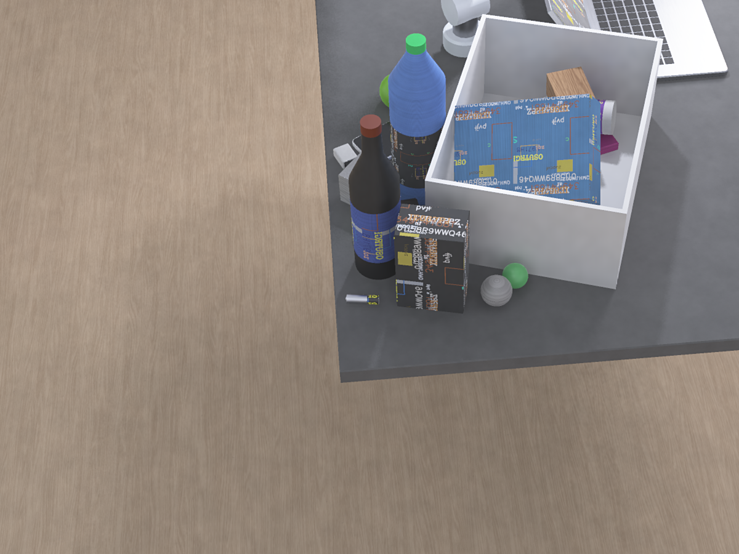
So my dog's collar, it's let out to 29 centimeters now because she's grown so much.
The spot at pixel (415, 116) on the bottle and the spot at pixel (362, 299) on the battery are 29 centimeters apart.
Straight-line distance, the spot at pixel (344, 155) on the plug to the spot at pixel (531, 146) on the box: 36 centimeters.
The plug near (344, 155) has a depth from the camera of 224 centimeters.
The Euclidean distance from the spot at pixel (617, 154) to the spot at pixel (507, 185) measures 30 centimeters.
